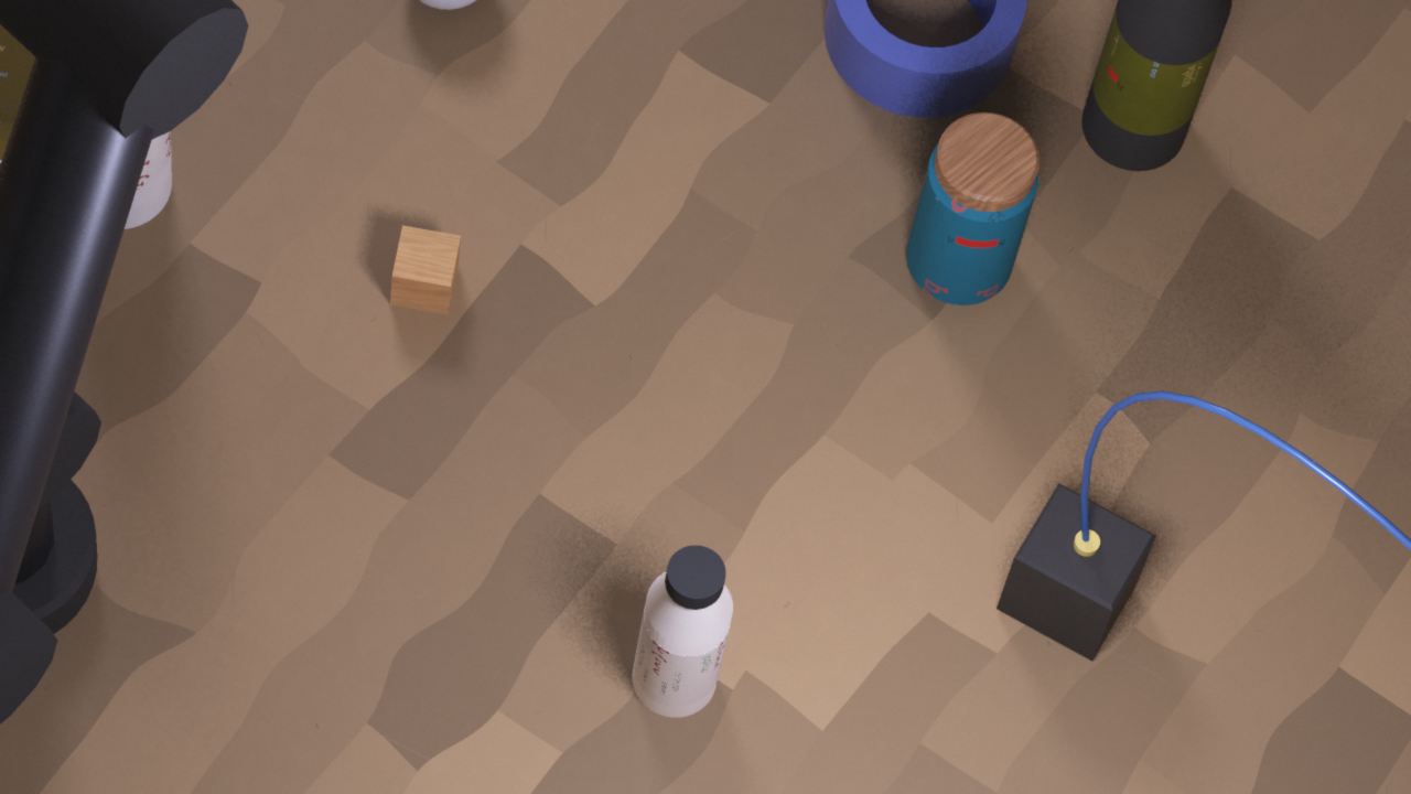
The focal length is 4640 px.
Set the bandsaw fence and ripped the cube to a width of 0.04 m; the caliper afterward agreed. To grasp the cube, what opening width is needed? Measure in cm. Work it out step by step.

Actual span ≈ 4.0 cm (given)
Answer: 4.0 cm
